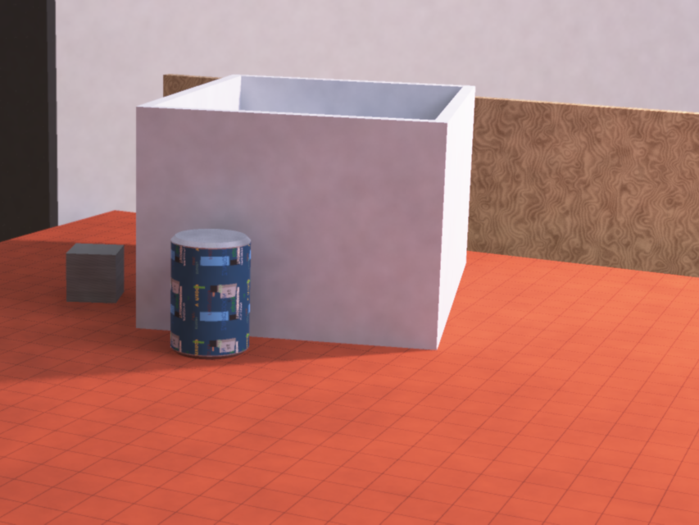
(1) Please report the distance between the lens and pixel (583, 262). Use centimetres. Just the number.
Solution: 189.5
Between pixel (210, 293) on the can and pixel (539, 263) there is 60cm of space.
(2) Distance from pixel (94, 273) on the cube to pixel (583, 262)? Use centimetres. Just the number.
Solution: 73.6
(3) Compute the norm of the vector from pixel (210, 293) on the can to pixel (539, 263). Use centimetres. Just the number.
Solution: 60
